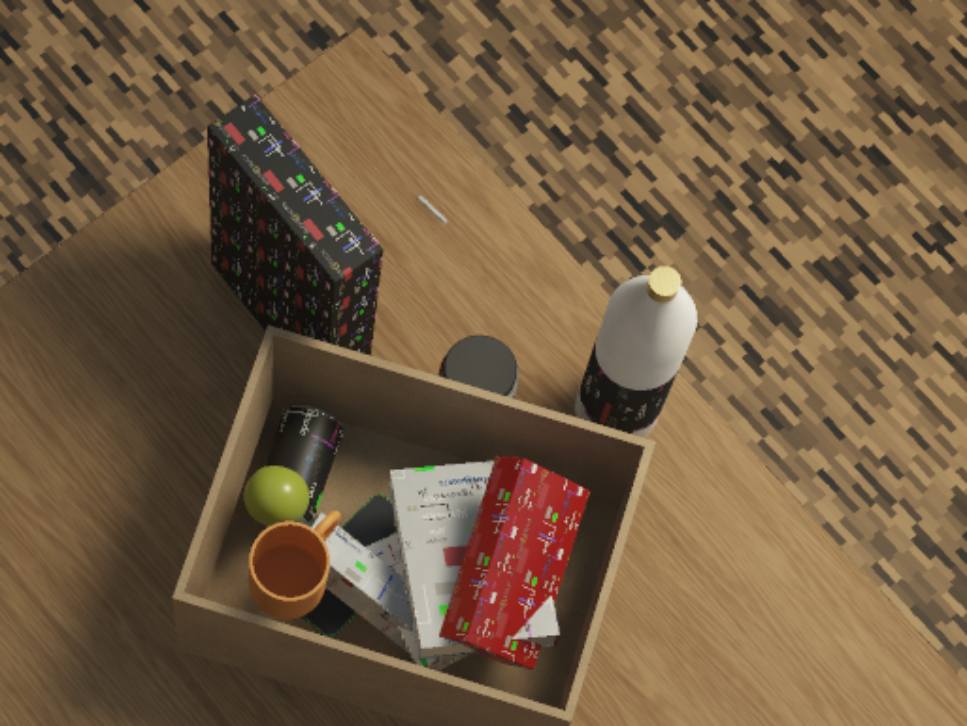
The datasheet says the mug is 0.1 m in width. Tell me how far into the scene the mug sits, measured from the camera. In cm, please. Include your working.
Actual span ≈ 10.0 cm (from the question)
Endpoints: (250, 552), (328, 569)
Span in the image = √((328 − 250)² + (569 − 552)²) = 80 px
Focal length ≈ 2430 px
Distance = focal length × actual span / span in the image = 2430 × 10.0 / 80 = 303.8 cm
